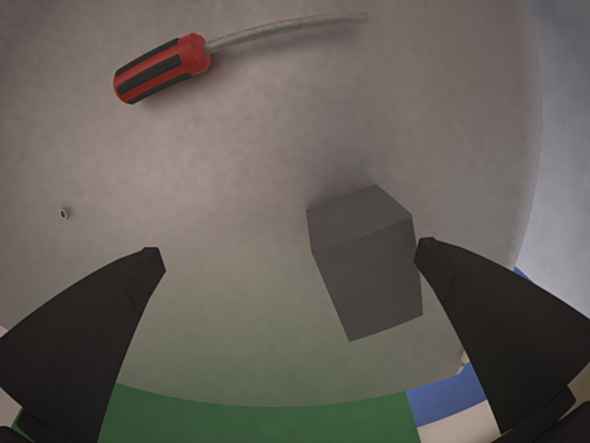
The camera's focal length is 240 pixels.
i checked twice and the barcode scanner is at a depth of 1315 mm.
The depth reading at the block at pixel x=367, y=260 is 99 mm.
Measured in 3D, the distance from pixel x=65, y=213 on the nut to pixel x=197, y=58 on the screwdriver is 167 mm.
